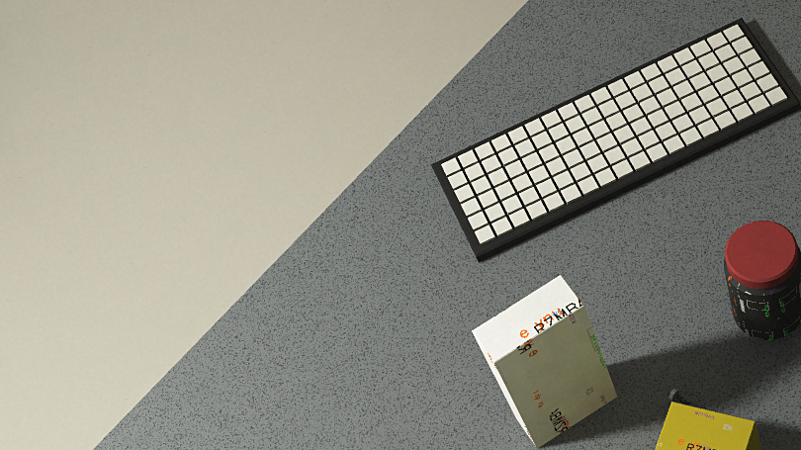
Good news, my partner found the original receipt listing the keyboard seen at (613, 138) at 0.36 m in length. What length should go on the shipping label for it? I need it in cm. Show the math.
Physical size ≈ 36.0 cm, as given
So the length is 36.0 cm.
